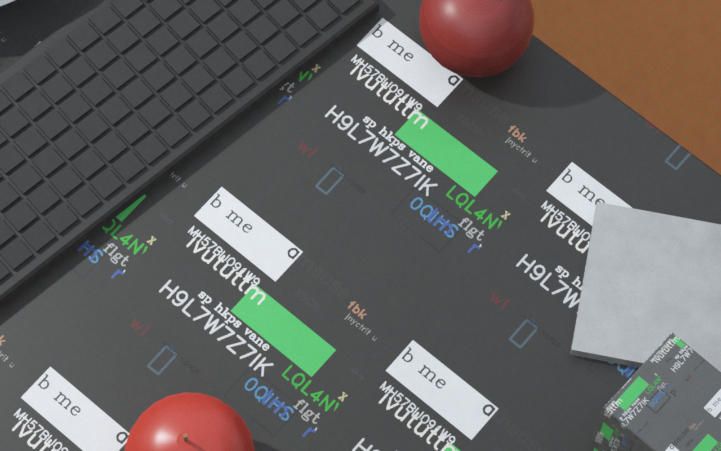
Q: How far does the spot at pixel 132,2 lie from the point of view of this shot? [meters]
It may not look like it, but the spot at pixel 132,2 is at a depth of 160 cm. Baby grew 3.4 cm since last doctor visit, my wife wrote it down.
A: 1.6 m
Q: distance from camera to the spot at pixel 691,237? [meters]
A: 1.54 m
